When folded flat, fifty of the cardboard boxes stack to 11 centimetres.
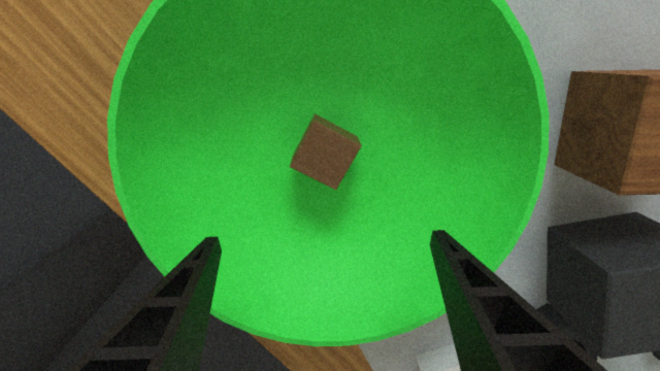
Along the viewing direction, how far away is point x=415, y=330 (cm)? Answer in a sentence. Its depth is about 23.1 centimetres.
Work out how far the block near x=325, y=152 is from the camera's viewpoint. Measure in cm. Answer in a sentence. The depth is 16.7 centimetres.
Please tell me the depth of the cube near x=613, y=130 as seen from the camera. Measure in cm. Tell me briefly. Depth: 15.6 centimetres.
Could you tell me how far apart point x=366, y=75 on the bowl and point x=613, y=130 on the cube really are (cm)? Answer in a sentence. I'd say 10.7 centimetres.
